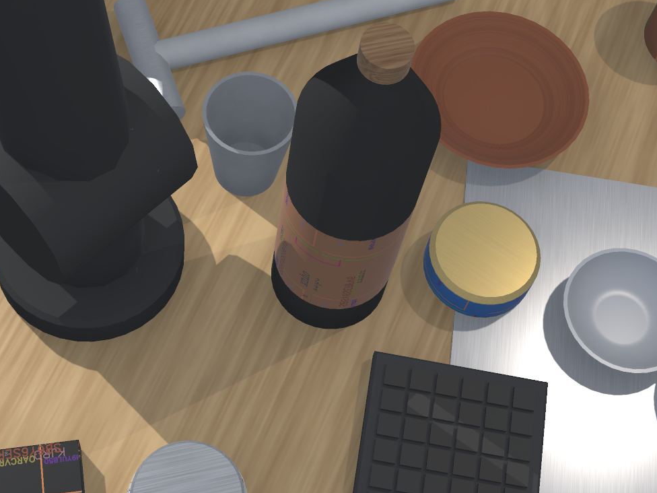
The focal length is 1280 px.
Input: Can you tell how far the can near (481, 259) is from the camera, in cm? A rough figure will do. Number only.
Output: 95
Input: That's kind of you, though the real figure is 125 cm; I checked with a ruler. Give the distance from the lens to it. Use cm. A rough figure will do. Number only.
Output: 125
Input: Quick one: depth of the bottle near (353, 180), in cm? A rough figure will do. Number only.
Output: 98
